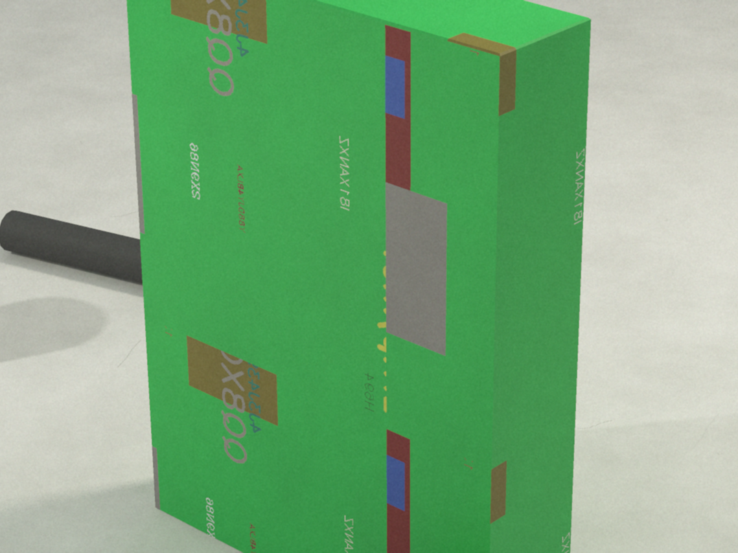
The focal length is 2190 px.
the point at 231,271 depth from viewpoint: 95 cm
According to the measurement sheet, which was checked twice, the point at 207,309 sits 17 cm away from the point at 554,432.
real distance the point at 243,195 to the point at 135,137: 7 cm
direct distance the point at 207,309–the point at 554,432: 17 cm
